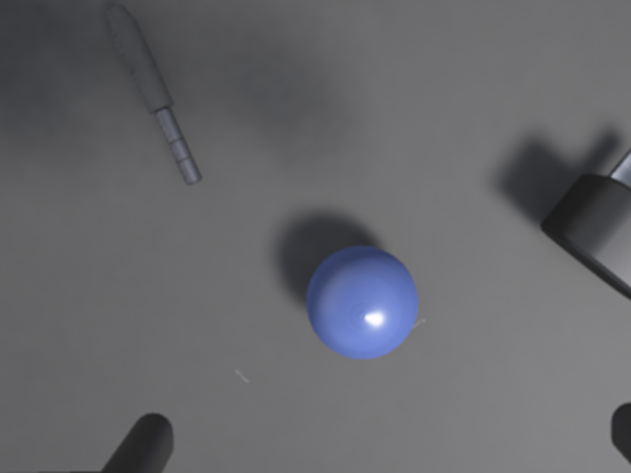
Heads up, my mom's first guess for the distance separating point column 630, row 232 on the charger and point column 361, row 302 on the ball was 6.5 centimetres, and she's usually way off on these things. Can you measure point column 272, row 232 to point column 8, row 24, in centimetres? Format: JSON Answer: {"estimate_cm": 12.5}
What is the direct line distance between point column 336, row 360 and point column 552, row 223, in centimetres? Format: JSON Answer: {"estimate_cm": 9.7}
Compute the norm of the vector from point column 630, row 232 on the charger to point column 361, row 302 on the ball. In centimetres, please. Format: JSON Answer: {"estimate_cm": 8.9}
